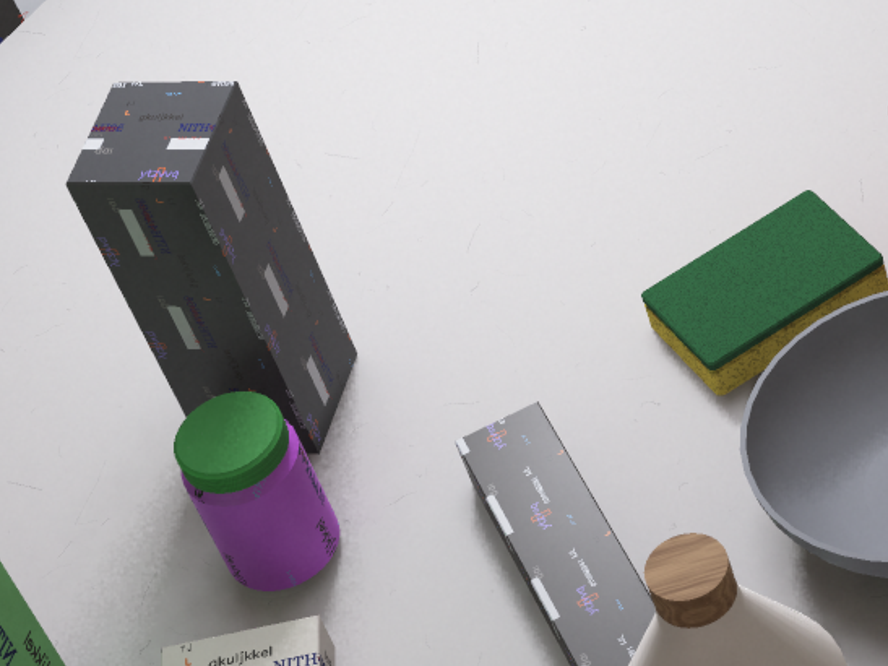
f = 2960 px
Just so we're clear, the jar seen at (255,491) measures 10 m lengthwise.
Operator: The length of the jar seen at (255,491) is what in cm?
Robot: About 10 cm, going by the photo. Is 10 m a typo?
